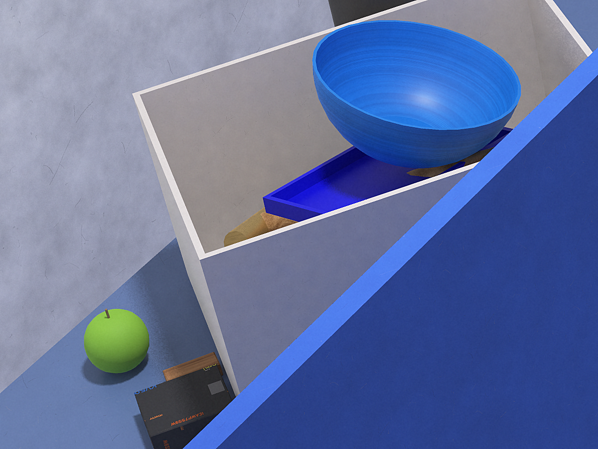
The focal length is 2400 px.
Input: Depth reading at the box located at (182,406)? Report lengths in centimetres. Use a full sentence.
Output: The range from the camera to the box located at (182,406) is 219 cm.
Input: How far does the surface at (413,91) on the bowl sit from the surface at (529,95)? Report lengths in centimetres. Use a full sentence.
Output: As the crow flies, the surface at (413,91) on the bowl to the surface at (529,95) is 18 cm.
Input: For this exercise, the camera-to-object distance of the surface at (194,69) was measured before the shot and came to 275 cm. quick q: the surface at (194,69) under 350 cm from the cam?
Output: Yes.
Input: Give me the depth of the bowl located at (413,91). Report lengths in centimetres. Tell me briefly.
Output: The depth of the bowl located at (413,91) is 209 cm.
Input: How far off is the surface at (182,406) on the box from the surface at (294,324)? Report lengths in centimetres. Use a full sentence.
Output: A straight line from the surface at (182,406) on the box to the surface at (294,324) would be 15 cm long.
